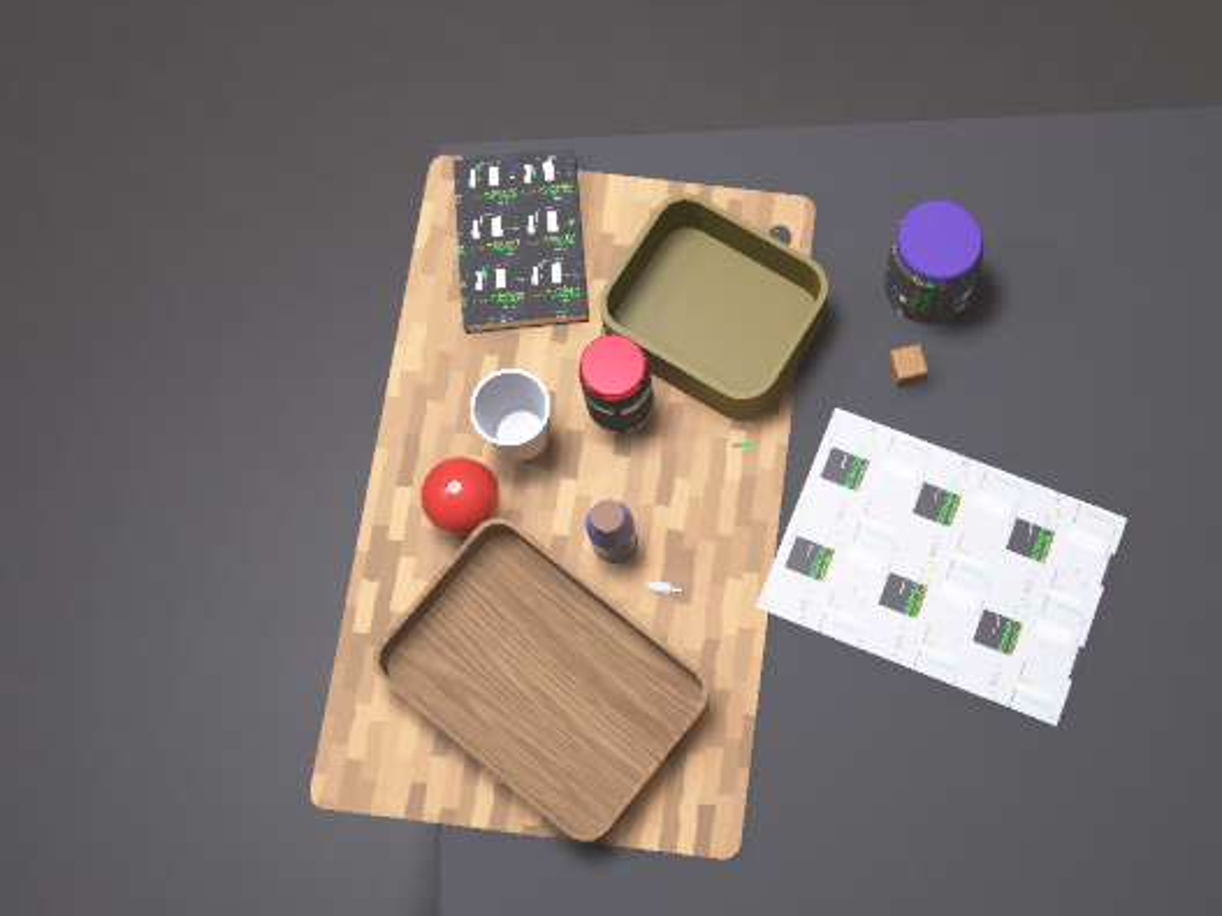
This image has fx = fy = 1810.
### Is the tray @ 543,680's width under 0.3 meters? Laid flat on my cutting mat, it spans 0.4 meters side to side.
no

